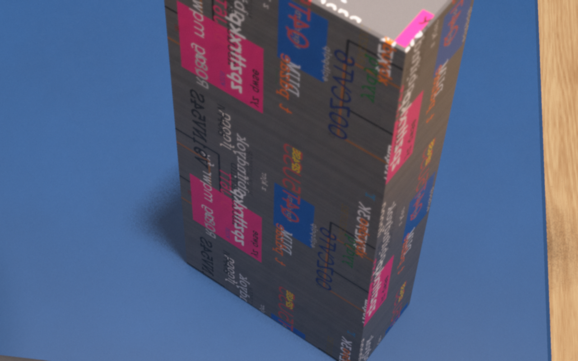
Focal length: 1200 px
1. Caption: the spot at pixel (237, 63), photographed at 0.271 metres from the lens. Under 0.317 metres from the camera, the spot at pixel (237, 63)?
Yes.
